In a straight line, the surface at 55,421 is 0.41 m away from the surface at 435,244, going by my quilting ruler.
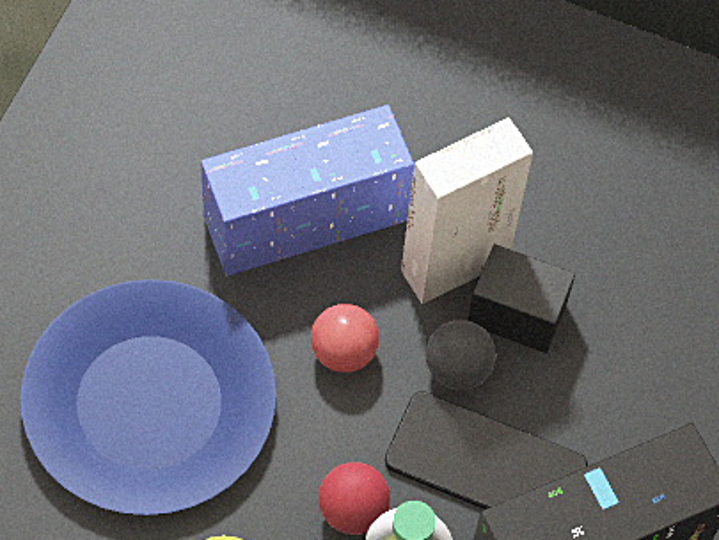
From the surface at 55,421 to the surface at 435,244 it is 0.41 m.
